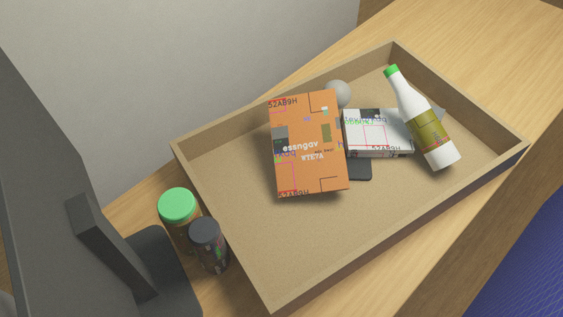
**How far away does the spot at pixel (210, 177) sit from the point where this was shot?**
It's 84.2 centimeters away.

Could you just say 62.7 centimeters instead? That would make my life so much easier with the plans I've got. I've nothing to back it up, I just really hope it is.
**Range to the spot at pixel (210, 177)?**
Looks like 84.2 centimeters.

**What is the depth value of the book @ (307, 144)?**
79.2 centimeters or so.

